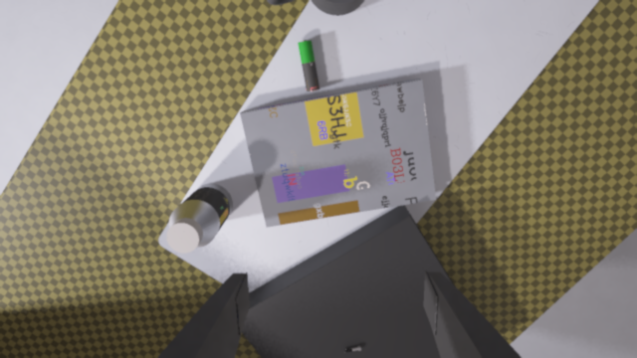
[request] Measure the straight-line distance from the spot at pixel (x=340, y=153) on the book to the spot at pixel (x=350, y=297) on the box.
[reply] about 16 centimeters
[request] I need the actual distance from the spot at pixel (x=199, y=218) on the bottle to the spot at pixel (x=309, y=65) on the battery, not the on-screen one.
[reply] about 18.7 centimeters
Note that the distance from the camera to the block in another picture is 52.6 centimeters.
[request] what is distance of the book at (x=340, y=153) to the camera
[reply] about 43.3 centimeters
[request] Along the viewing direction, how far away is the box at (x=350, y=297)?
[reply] about 45.4 centimeters
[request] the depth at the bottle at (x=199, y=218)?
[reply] about 39.1 centimeters
